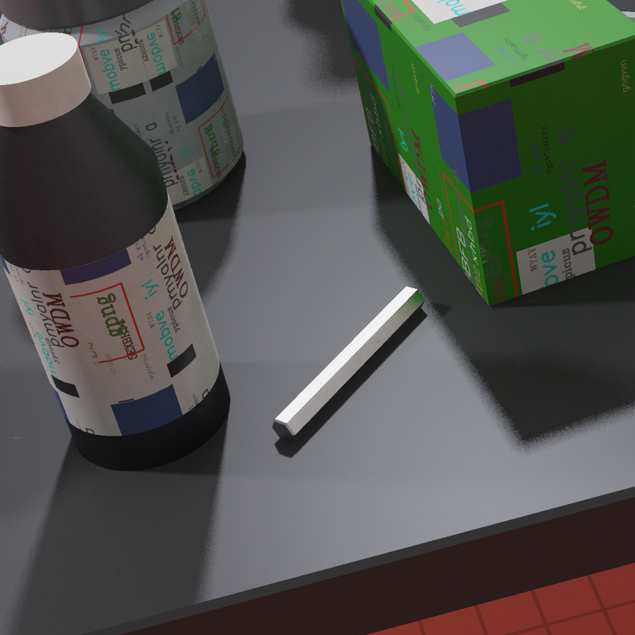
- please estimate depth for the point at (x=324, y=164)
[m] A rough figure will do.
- Close to 0.58 m.
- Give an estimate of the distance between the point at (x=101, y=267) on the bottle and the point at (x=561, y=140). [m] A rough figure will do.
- About 0.15 m, straight-line.
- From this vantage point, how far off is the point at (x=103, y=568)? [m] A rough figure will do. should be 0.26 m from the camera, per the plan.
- Around 0.42 m.
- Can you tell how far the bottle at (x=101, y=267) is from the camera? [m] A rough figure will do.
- About 0.41 m from the camera.
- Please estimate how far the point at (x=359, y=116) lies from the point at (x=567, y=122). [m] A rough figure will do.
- Roughly 0.17 m in a straight line.
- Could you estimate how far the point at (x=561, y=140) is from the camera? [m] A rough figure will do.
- It's about 0.46 m away.
